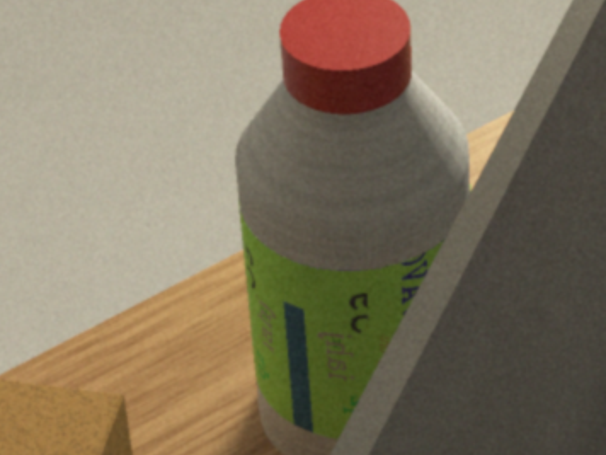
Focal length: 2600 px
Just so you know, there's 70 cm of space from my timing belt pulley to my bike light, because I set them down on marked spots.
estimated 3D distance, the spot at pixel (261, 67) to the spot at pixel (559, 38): 133.4 cm
